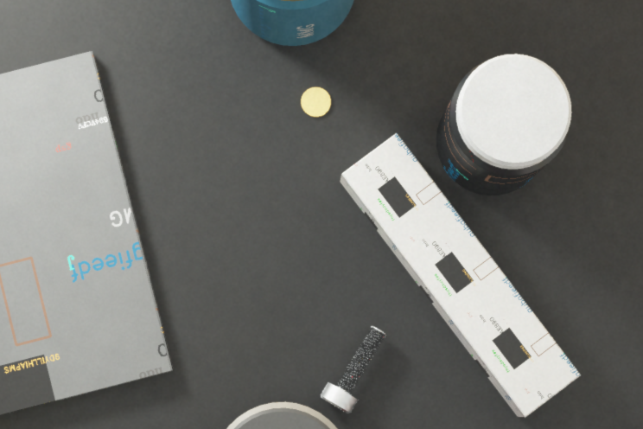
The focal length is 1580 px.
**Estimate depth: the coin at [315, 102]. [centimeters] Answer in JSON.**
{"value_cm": 105.8}

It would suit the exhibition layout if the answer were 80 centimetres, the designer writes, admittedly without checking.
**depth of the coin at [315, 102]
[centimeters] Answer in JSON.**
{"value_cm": 105.8}

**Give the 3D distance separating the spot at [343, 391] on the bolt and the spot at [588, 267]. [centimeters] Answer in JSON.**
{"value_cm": 18.5}

